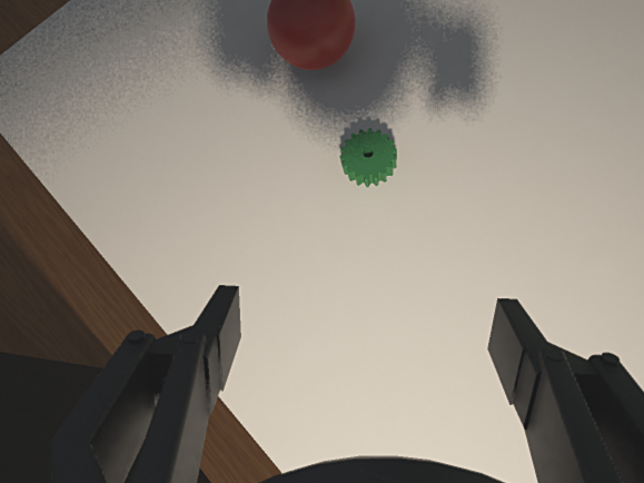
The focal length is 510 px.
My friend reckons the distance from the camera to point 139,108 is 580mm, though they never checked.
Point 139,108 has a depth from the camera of 420mm.
